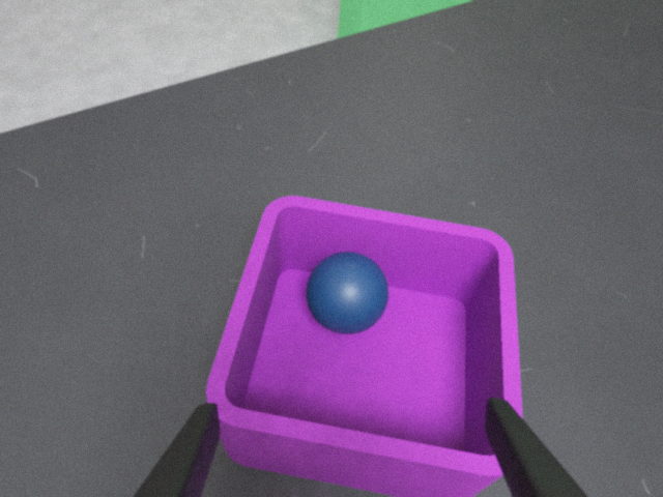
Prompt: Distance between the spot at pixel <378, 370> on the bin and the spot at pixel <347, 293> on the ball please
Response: approximately 52 millimeters

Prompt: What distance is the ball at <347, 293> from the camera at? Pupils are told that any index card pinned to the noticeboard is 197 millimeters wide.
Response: approximately 258 millimeters

